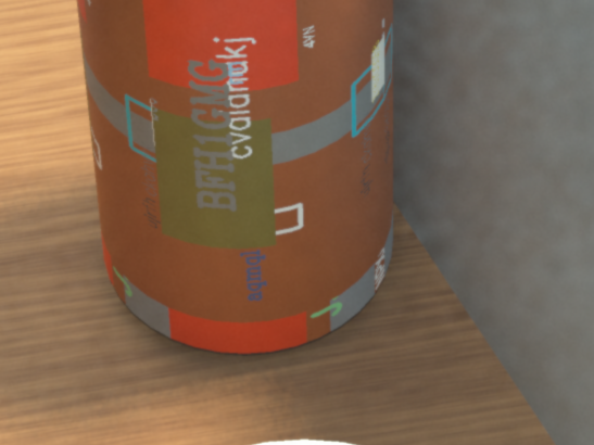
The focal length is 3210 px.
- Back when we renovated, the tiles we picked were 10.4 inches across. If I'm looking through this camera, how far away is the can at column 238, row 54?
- 25.1 inches
